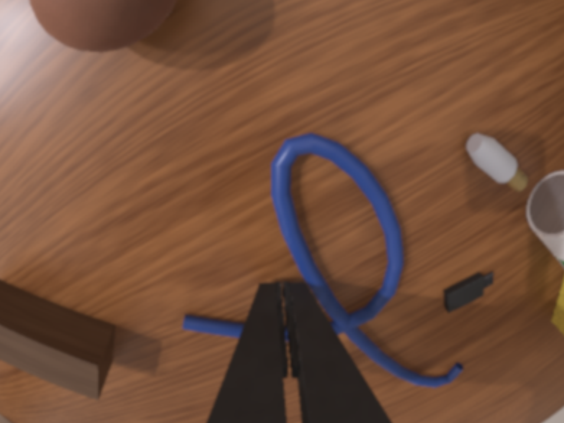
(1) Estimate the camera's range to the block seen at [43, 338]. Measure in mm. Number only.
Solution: 109
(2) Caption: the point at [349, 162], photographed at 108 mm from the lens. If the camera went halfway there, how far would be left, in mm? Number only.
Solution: 54
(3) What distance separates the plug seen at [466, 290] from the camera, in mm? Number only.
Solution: 141
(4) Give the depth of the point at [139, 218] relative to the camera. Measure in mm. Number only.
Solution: 116
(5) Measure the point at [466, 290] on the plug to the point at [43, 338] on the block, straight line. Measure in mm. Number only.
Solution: 194
